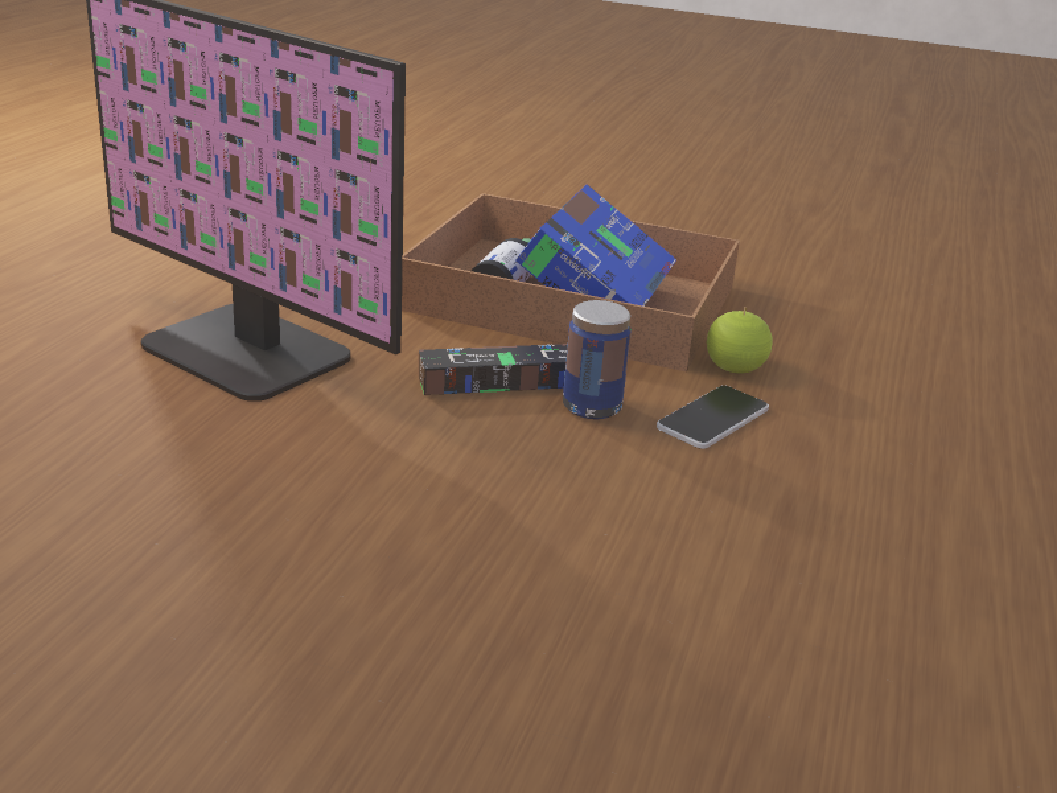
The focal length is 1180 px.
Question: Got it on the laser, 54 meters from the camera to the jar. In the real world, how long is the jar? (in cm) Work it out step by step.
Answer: 54 meters can't be right, so I'll go by the picture.
Depth ≈ 134.1 cm
Opposite edges: (590, 418), (603, 300)
Size in pixels = √((603 − 590)² + (418 − 300)²) = 119 px
Physical size = depth × size in pixels / focal length = 134.1 × 119 / 1180 = 13.5 cm
